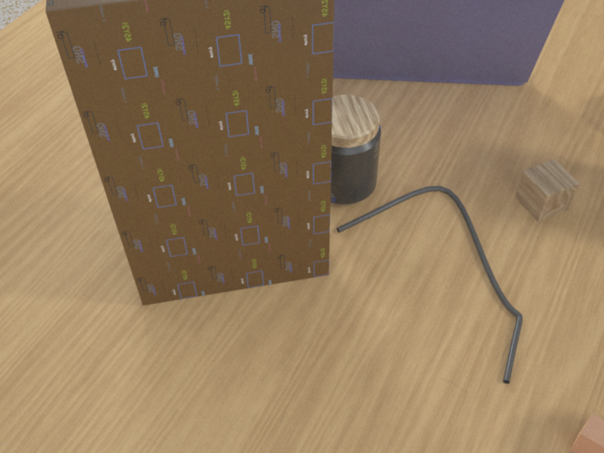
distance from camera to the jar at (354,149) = 682 millimetres.
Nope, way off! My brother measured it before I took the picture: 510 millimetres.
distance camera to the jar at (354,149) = 510 millimetres.
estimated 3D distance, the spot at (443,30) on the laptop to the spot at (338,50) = 92 millimetres.
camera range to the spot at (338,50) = 618 millimetres.
